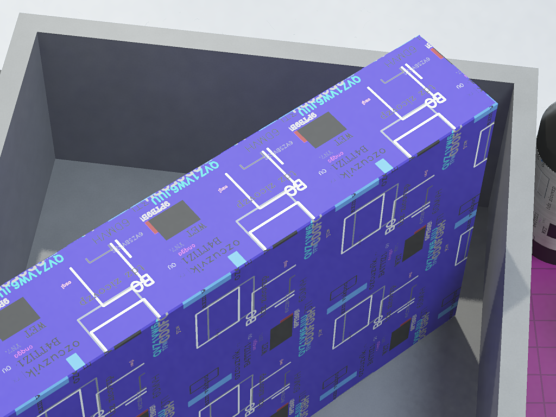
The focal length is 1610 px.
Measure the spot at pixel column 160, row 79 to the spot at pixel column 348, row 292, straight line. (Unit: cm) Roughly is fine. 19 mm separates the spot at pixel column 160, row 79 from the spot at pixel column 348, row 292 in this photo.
That 19 mm doesn't fit this picture. I'd estimate 19 cm.
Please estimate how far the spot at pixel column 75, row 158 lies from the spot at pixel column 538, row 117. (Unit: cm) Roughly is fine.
~116 cm
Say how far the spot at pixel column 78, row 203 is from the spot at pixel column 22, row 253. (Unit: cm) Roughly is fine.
~6 cm
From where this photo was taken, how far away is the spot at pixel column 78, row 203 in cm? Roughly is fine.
~99 cm
